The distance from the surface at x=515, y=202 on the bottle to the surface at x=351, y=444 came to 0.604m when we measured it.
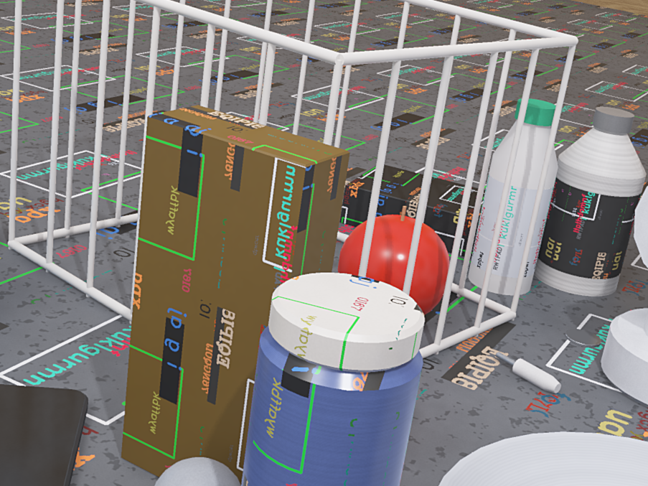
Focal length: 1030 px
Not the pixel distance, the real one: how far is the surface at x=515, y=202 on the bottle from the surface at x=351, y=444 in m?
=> 0.604m
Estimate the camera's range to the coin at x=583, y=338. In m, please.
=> Approximately 1.034m
